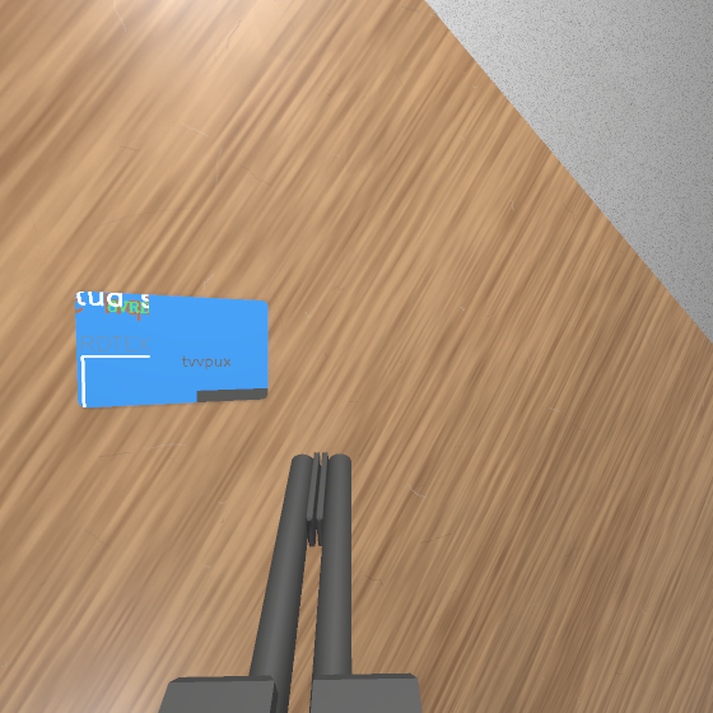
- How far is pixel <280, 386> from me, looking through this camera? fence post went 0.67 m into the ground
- About 0.195 m.
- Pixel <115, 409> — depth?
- About 0.168 m.
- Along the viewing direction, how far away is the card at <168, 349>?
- About 0.174 m.
